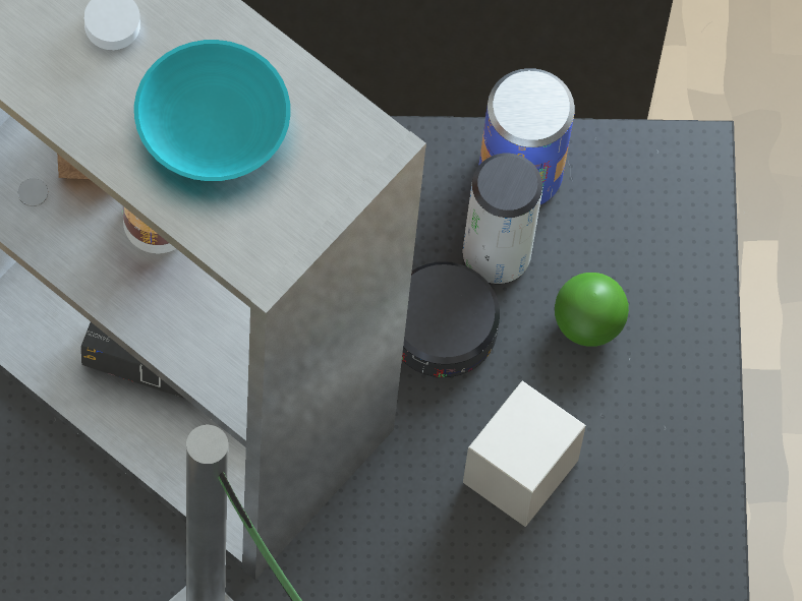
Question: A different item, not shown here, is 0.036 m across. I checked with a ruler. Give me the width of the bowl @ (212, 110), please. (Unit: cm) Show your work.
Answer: Distance ≈ 302.3 cm
Endpoints: (134, 110), (289, 110)
Span in pixels = 289 - 134 = 155 px
Focal length ≈ 4610 px
True span = distance · span in pixels / focal length = 302.3 · 155 / 4610 = 10.2 cm
